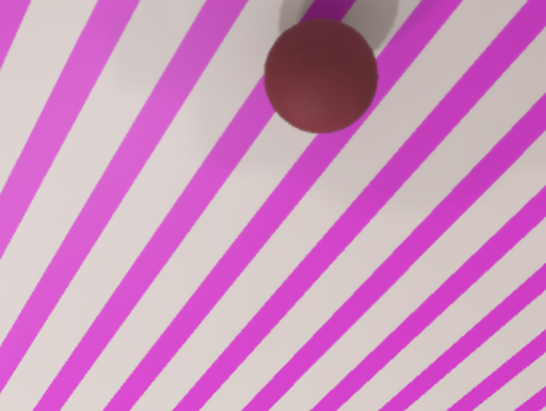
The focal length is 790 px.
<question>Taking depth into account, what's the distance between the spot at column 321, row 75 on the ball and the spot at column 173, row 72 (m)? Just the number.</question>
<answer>0.058</answer>
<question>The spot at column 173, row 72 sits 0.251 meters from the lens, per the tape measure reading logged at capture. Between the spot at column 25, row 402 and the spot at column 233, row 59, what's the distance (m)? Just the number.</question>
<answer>0.207</answer>
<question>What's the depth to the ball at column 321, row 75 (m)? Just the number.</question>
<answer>0.215</answer>
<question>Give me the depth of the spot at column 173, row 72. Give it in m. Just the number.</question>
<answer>0.251</answer>
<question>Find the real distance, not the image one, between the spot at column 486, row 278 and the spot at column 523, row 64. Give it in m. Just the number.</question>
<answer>0.099</answer>
